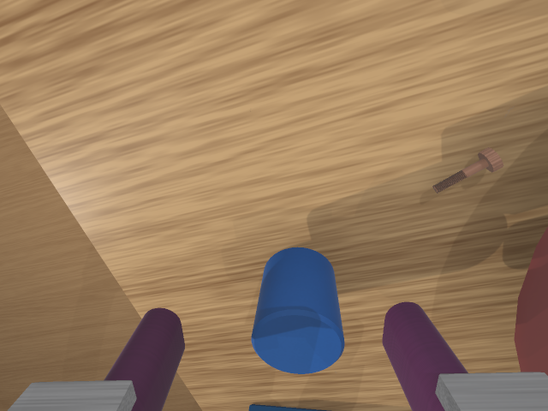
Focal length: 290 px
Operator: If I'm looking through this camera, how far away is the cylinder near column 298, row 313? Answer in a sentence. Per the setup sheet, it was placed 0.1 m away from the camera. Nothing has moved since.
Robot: The cylinder near column 298, row 313 is at a depth of 0.1 m.
